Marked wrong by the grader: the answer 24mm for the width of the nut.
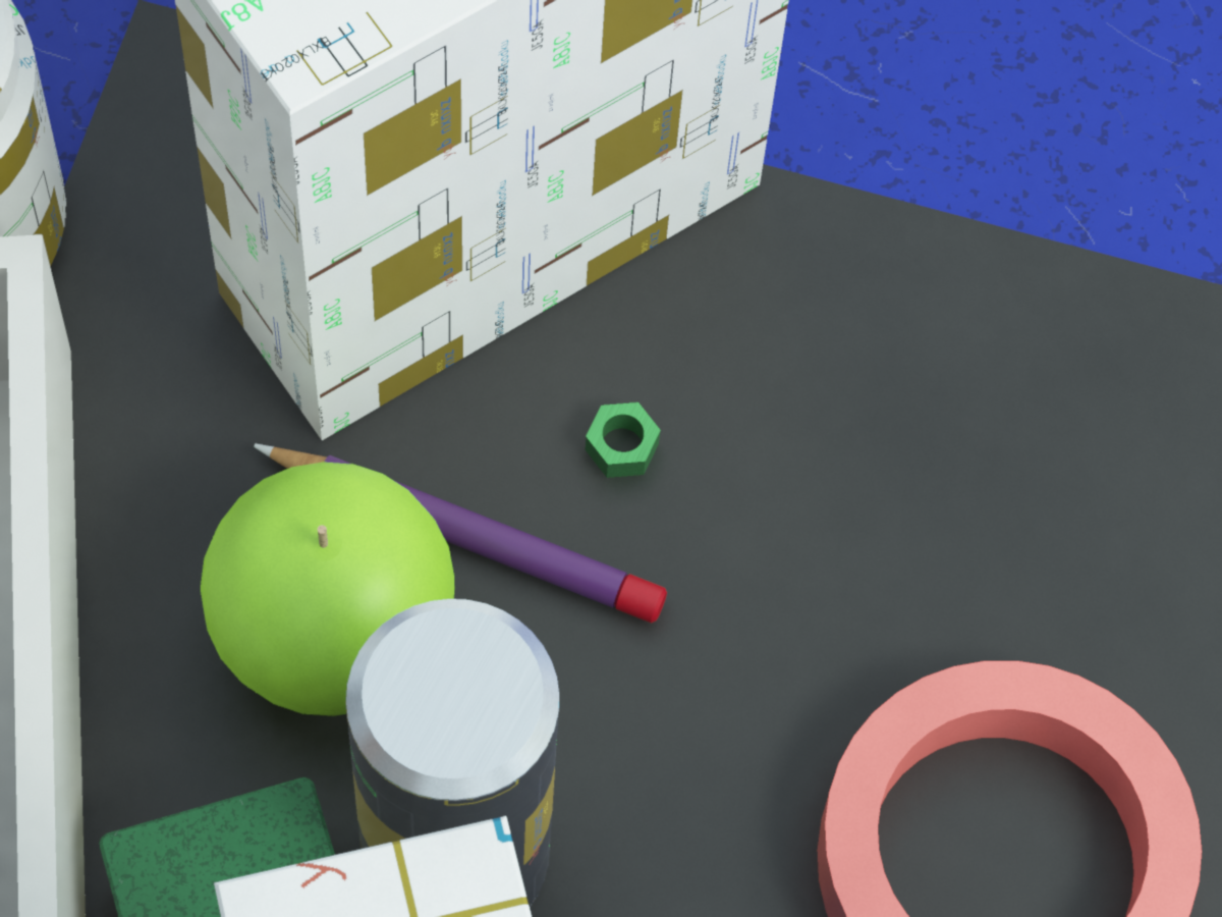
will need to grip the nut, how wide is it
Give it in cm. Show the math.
Distance from the camera ≈ 101.1 cm
Edges: (586, 442), (659, 437)
Size in the image = √((659 − 586)² + (442 − 437)²) = 73 px
Focal length ≈ 3410 px
True size = distance from the camera × size in the image / focal length = 101.1 × 73 / 3410 = 2.2 cm
